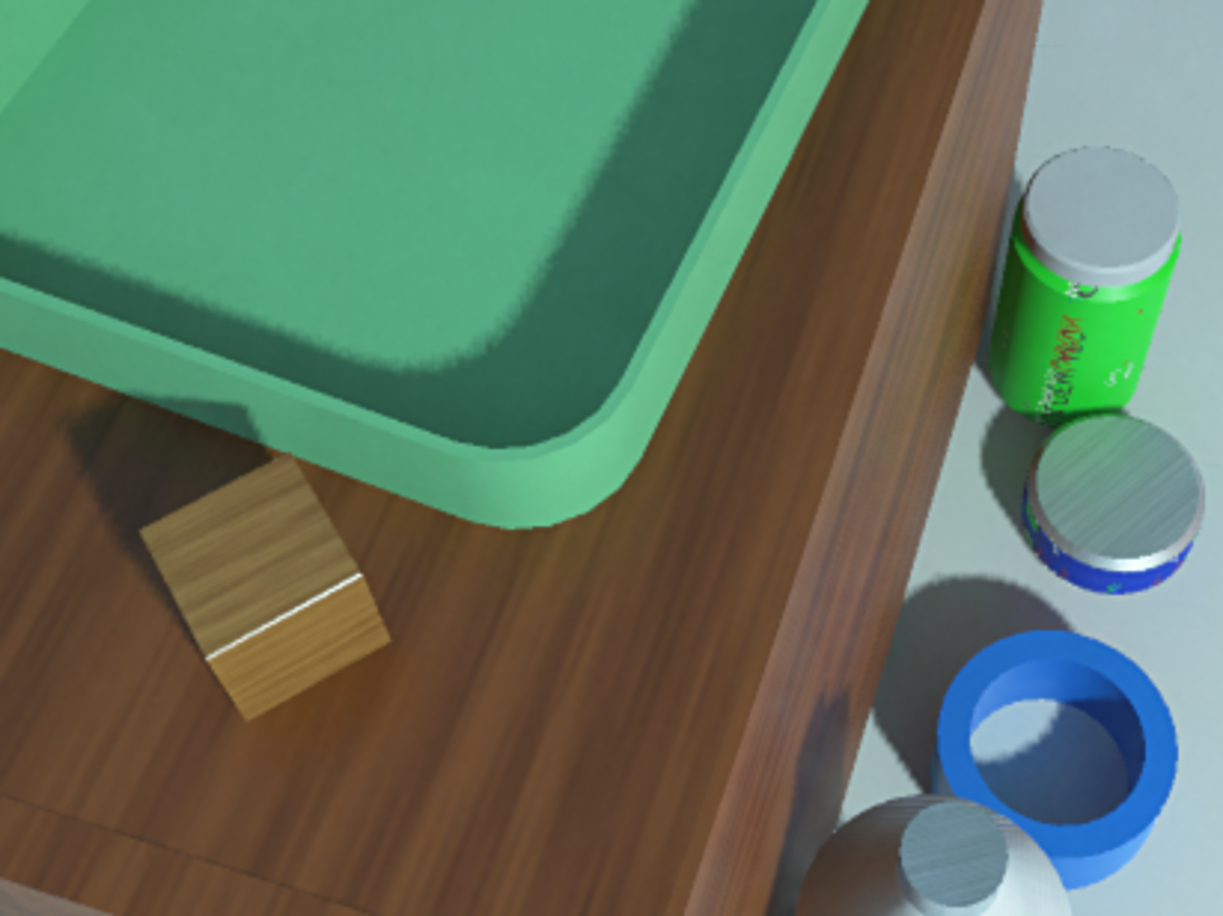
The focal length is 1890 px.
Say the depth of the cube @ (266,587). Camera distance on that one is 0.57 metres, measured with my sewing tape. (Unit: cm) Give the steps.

Depth ≈ 57.0 cm (given)
Answer: 57.0 cm
